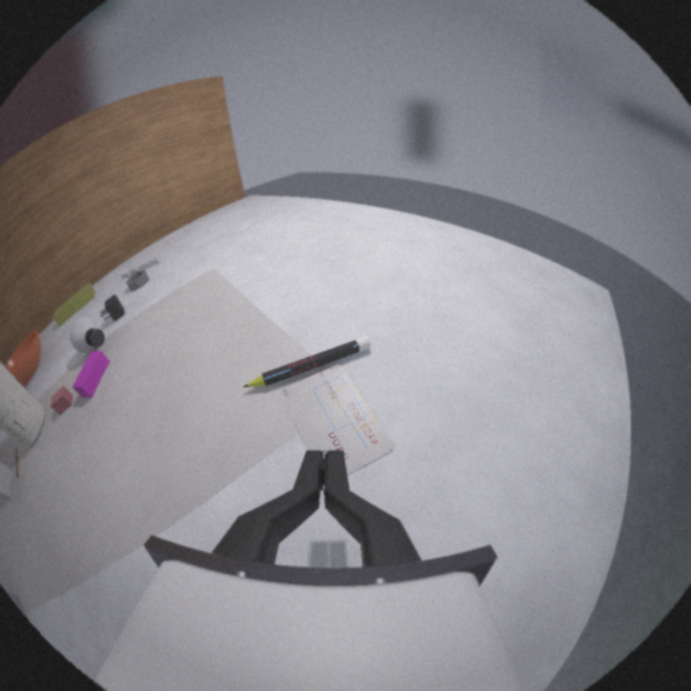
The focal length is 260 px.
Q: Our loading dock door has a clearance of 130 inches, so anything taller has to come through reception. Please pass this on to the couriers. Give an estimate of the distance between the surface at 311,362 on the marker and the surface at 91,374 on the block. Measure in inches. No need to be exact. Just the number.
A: 11
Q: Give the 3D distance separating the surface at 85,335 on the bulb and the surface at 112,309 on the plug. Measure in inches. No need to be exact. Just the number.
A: 3
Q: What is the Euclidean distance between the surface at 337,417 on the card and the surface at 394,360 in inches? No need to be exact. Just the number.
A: 3
